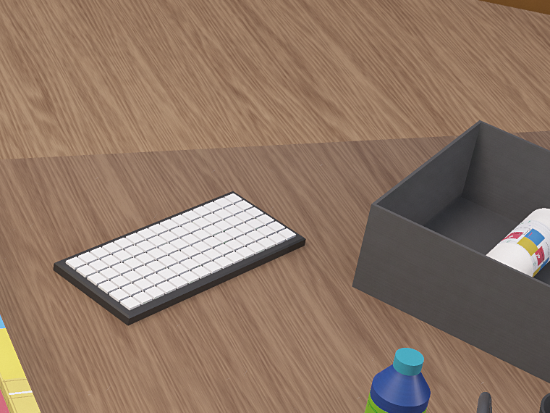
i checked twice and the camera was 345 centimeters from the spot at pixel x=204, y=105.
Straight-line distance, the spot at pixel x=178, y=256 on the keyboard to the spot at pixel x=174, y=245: 2 centimeters.
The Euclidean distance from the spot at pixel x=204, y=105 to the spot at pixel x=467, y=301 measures 180 centimeters.
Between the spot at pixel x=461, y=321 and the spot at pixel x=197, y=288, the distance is 27 centimeters.
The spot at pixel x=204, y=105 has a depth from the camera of 345 centimeters.
